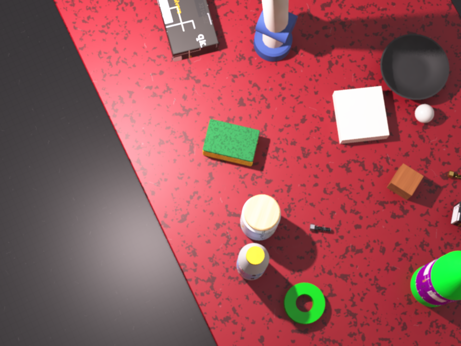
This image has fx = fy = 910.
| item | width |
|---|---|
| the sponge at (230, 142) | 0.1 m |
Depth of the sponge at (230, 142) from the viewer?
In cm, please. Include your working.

Actual size = 10.0 cm (given)
Endpoints: (205, 136), (255, 148)
Apparent size = √((255 − 205)² + (148 − 136)²) = 51 px
Depth = focal length × actual size ÷ apparent size = 910 × 10.0 ÷ 51 = 178.4 cm
